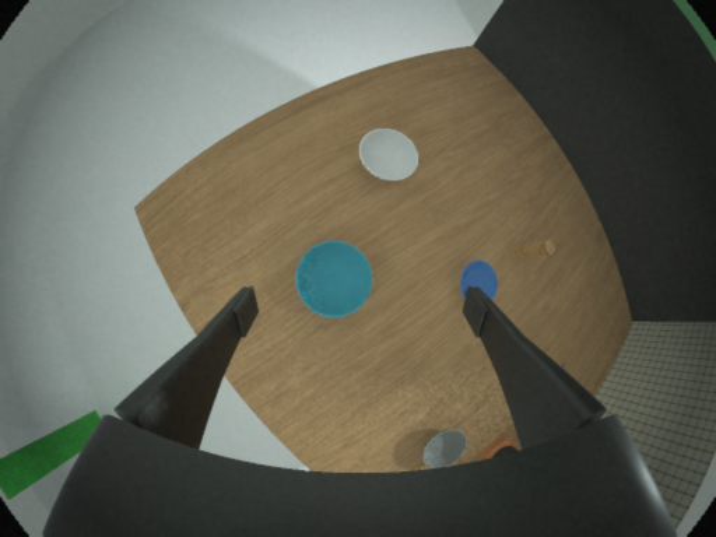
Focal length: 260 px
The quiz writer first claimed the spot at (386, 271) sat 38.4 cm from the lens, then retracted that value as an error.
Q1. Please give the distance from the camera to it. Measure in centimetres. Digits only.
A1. 39.7

